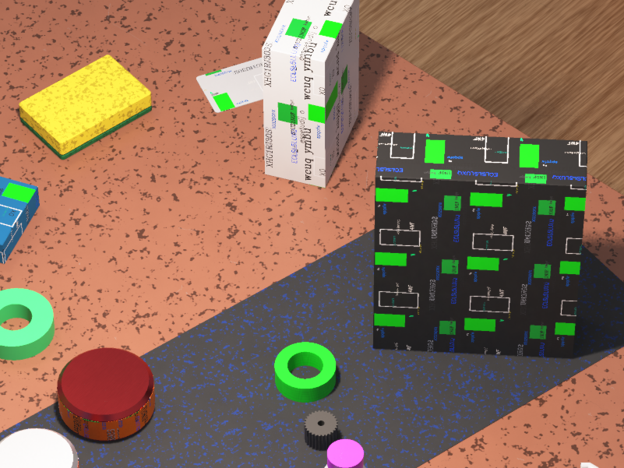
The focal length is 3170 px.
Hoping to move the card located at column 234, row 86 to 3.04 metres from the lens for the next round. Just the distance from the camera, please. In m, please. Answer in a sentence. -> The card located at column 234, row 86 is at a depth of 3.08 metres.
